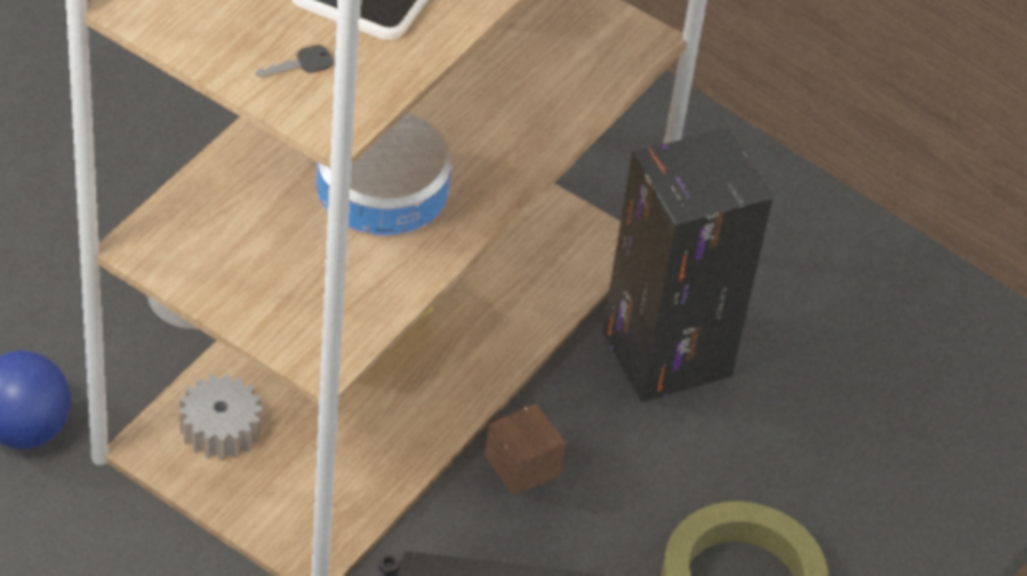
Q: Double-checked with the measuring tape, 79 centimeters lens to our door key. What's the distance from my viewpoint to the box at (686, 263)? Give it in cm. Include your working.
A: Real size: about 9.7 cm
Endpoints: (615, 253), (753, 276)
Size in the image = sqrt((753 - 615)^2 + (276 - 253)^2) = 140 px
Focal length: about 2750 px
Depth = focal length * real size / size in the image = 2750 * 9.7 / 140 = 190.5 cm
